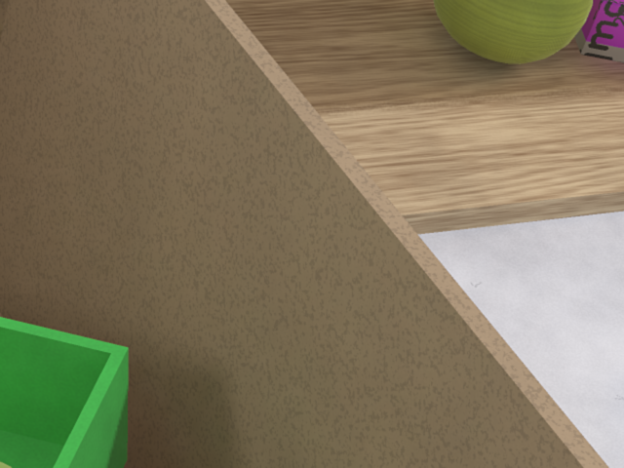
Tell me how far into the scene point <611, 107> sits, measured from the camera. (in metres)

Seen from the camera, point <611, 107> lies at a depth of 0.883 m.

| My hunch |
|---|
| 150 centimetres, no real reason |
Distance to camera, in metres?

Point <611, 107> sits 0.883 m from the camera.

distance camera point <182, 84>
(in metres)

Seen from the camera, point <182, 84> lies at a depth of 0.55 m.

